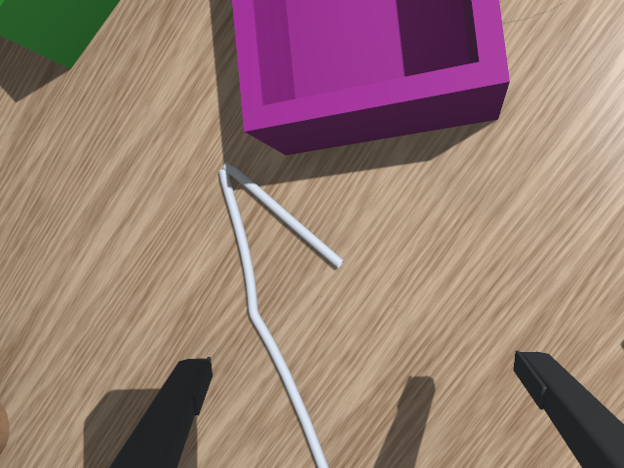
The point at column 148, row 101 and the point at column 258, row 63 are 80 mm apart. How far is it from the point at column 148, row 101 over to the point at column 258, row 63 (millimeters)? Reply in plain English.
80 millimeters, as you mentioned.
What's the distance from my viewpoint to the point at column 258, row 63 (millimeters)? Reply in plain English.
The camera is 157 millimeters from the point at column 258, row 63.
